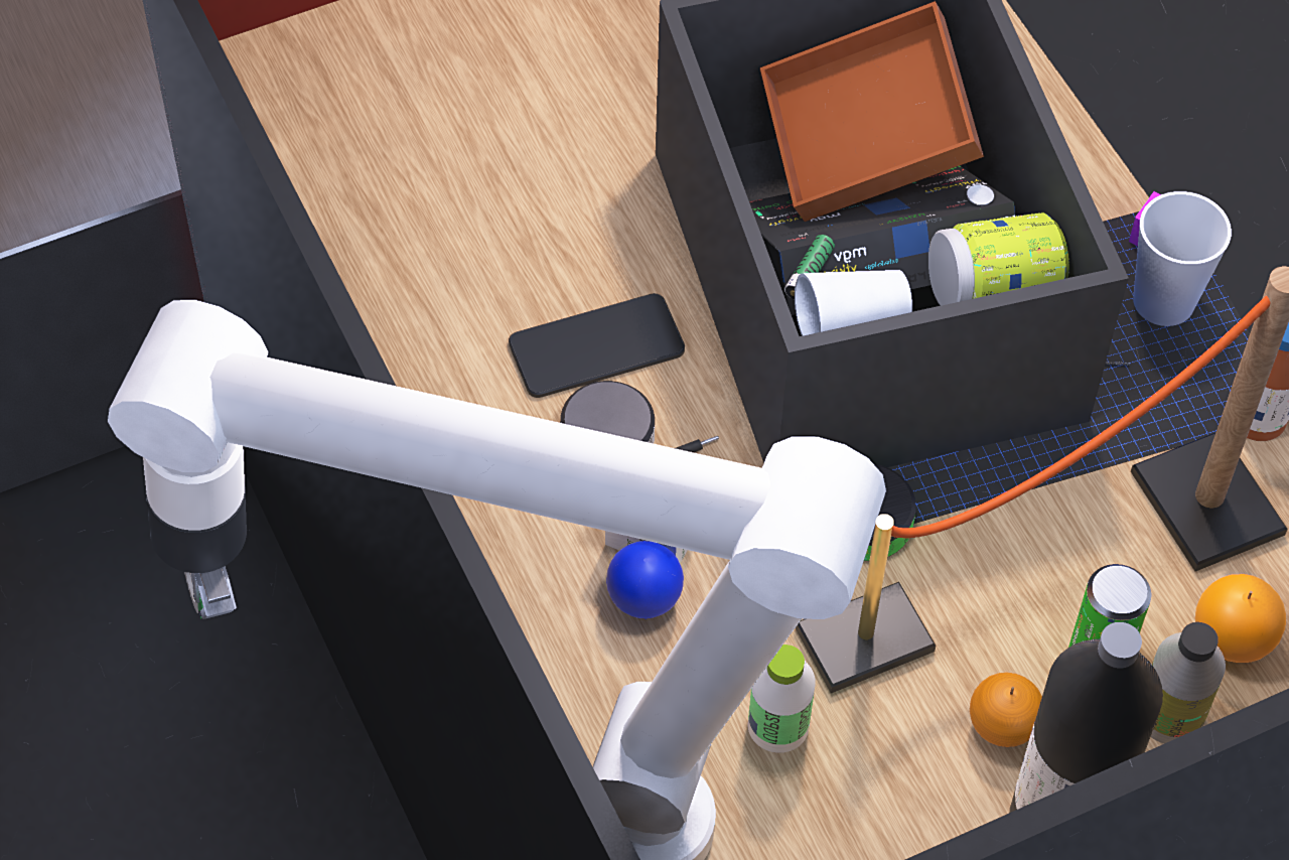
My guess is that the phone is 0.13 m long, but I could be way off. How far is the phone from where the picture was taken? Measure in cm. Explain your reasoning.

Actual size: about 15.2 cm
Edges: (518, 367), (674, 322)
Apparent size = sqrt((674 - 518)^2 + (367 - 322)^2) = 162 px
Focal length: about 2750 px
Depth = focal length * actual size / apparent size = 2750 * 15.2 / 162 = 258.0 cm
